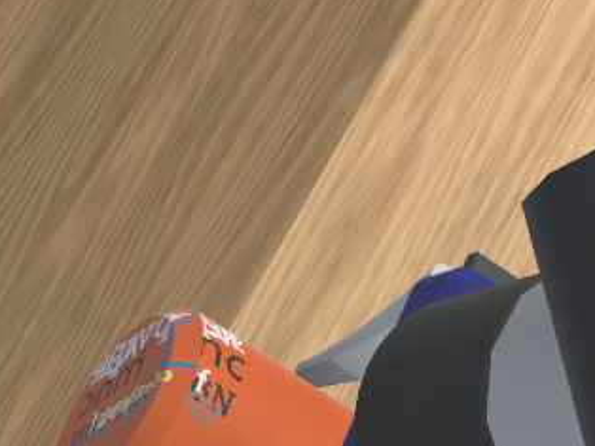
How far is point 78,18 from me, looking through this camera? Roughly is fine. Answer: 236cm
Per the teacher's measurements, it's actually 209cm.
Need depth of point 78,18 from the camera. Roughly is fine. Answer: 209cm
